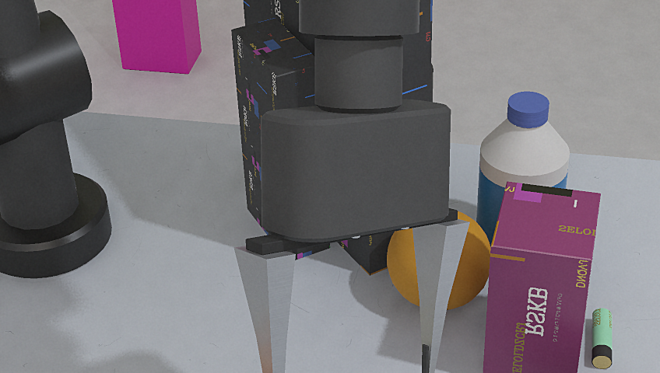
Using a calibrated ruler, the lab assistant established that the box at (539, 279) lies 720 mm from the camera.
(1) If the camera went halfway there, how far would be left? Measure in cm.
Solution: 36
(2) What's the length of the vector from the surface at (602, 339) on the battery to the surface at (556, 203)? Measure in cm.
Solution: 10.9
